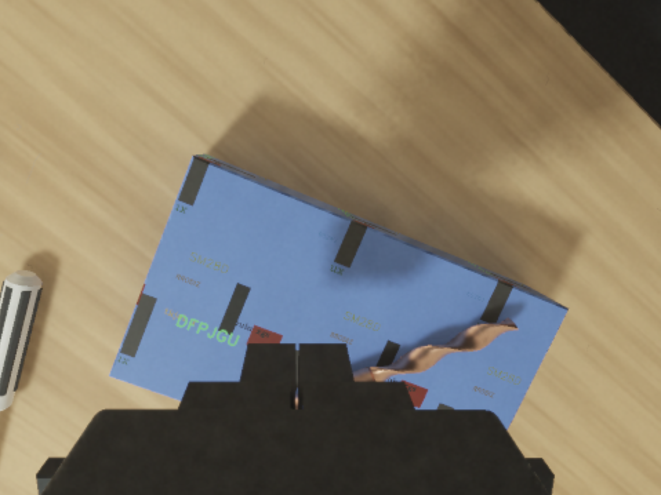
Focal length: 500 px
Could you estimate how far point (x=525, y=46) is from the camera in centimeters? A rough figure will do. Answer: ~21 centimetres.
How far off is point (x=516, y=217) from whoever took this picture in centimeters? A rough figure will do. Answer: ~22 centimetres.
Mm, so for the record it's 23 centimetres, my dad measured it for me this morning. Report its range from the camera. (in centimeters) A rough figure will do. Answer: 23 centimetres.
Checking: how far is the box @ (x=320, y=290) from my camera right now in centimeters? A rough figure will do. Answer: ~19 centimetres.
